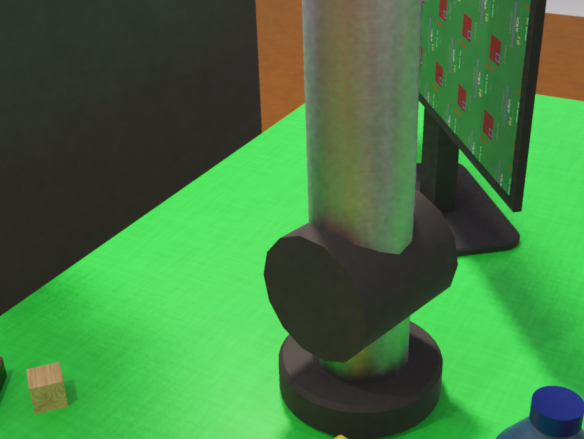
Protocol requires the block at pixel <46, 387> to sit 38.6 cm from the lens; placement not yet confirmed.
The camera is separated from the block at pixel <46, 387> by 70.3 cm.
